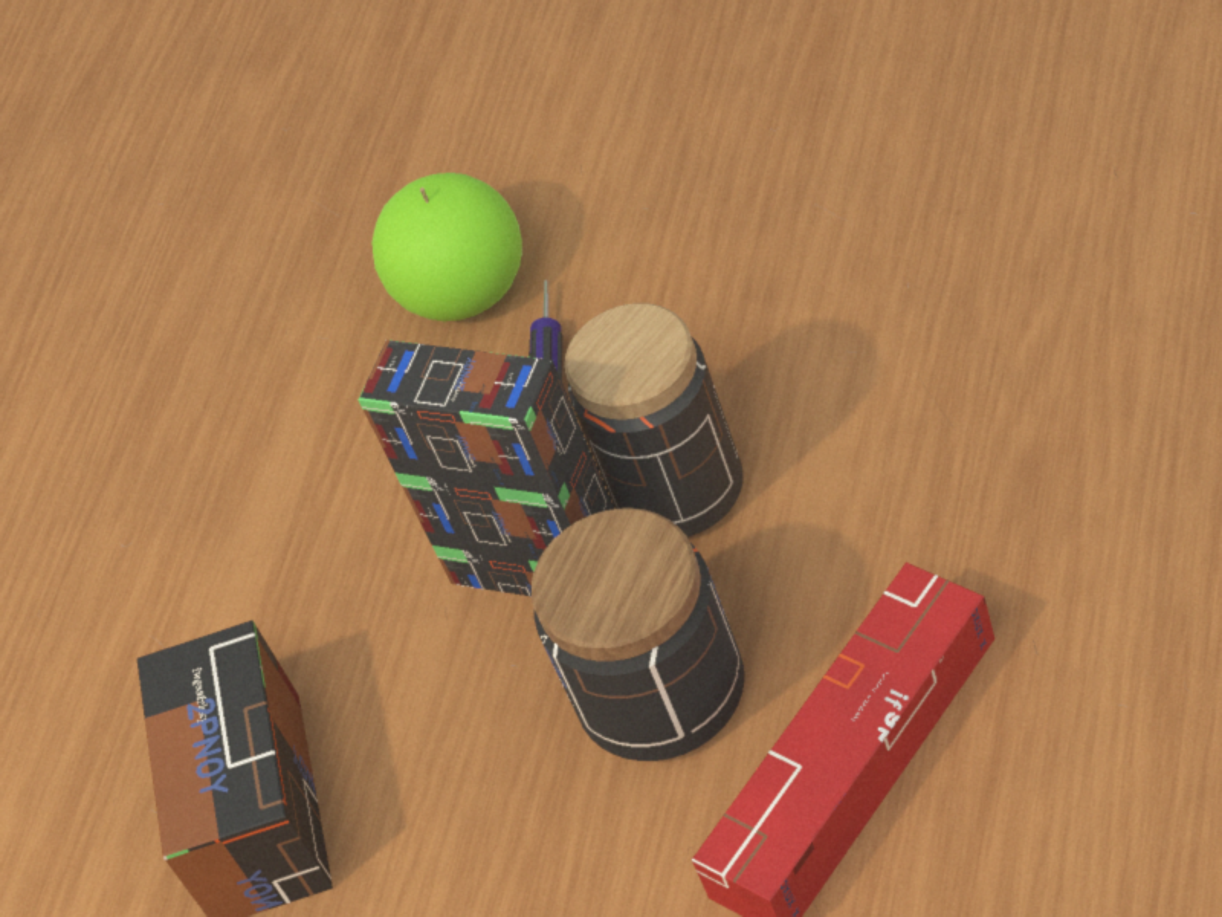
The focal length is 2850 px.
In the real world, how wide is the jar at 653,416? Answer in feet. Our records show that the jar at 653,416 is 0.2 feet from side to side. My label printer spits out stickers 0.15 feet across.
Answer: 0.2 feet
